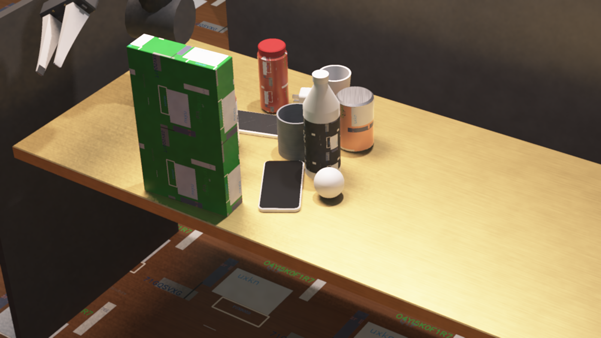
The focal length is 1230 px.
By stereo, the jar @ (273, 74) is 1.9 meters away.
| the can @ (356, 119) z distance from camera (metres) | 1.81 |
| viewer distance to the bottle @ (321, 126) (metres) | 1.73 |
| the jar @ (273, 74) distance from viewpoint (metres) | 1.9 |
